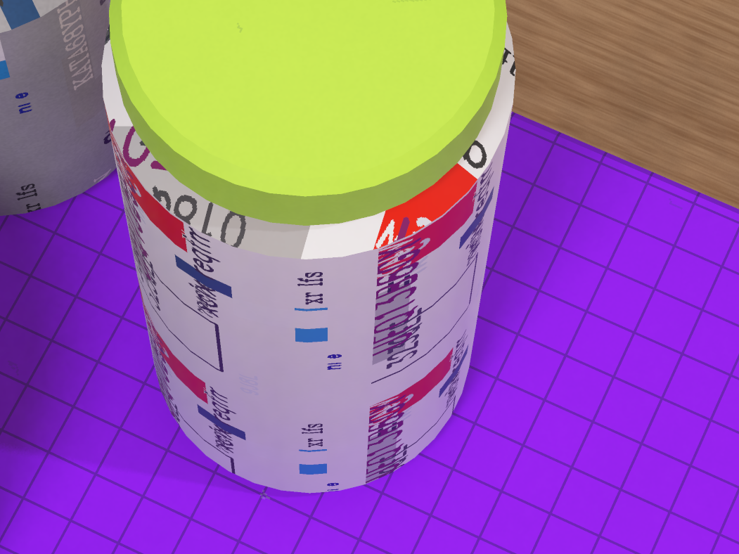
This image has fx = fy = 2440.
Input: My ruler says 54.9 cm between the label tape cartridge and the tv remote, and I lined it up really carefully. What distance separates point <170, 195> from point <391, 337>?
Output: roughly 5.7 cm
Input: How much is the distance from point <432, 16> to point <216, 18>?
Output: roughly 3.2 cm
